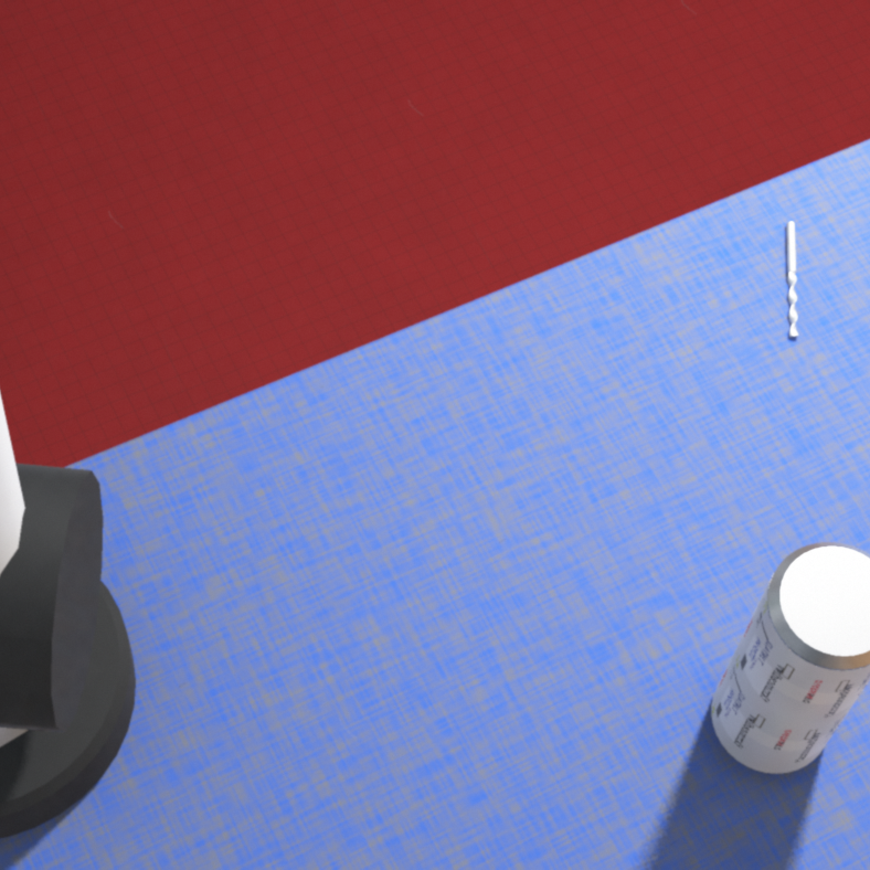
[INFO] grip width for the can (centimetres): 5.1
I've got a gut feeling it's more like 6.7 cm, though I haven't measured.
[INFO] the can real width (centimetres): 5.1
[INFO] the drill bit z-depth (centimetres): 98.1
